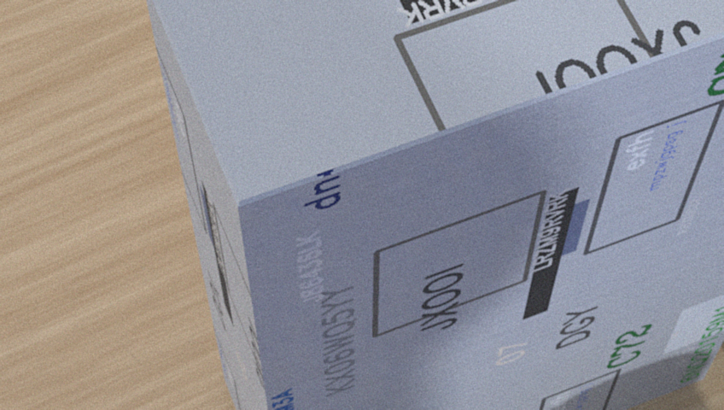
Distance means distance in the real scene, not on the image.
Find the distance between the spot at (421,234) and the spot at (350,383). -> ~77 mm
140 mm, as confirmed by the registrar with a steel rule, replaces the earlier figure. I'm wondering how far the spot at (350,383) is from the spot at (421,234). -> You said it's 140 mm.
